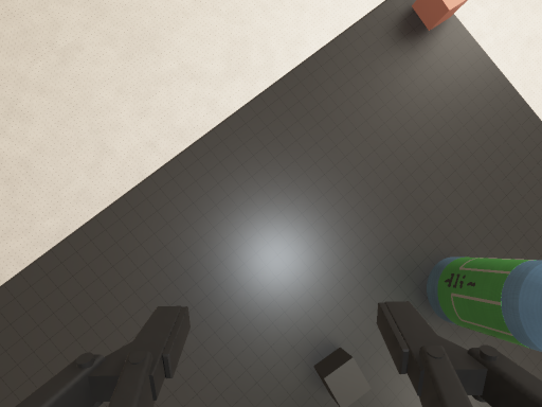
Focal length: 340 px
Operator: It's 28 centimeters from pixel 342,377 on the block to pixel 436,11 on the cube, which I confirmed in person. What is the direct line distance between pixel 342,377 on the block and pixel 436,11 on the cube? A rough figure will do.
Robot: 28 centimeters
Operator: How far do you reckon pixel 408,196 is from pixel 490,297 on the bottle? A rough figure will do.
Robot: 9 centimeters
